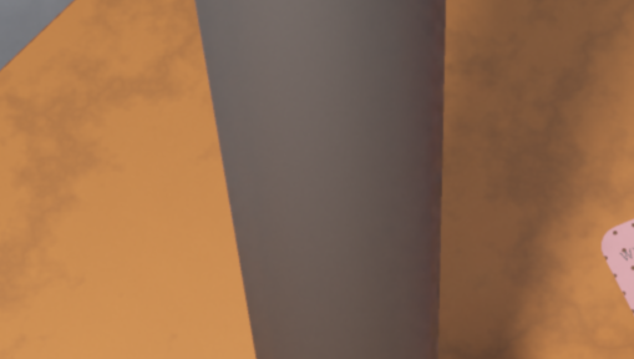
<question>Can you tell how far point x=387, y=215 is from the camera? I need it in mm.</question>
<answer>717</answer>
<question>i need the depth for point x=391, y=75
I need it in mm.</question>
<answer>638</answer>
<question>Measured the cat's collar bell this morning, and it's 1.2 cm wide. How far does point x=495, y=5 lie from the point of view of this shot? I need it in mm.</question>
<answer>1318</answer>
